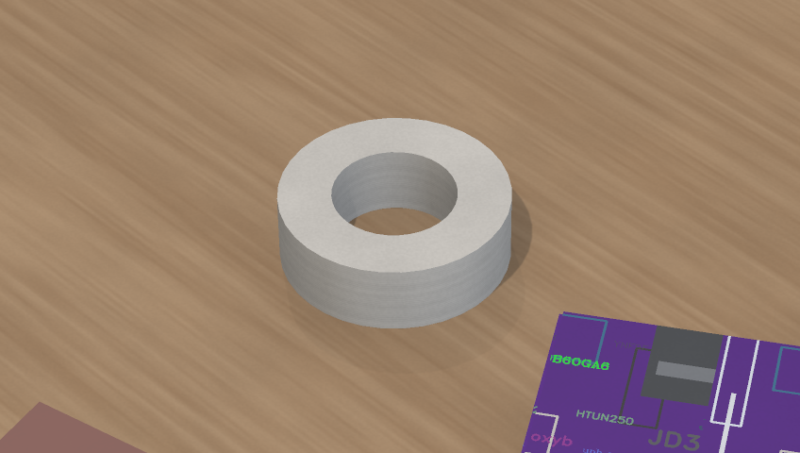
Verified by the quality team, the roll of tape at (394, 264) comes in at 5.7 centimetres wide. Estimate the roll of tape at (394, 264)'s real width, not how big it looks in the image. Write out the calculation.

True size = 5.7 cm (your figure)
Answer: 5.7 cm
